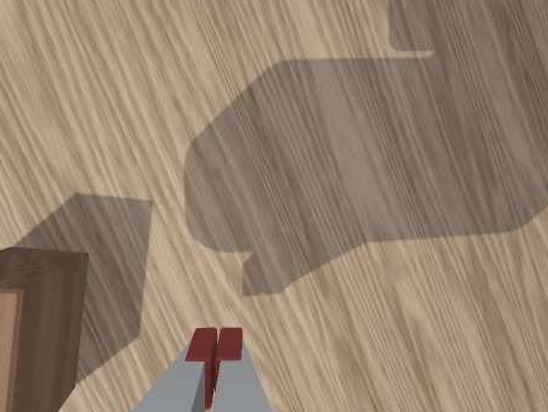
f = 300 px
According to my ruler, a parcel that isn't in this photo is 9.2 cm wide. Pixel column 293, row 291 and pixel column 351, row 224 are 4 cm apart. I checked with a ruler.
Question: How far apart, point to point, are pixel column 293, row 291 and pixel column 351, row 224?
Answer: 4 cm

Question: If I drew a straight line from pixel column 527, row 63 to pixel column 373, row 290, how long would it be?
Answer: 13 cm

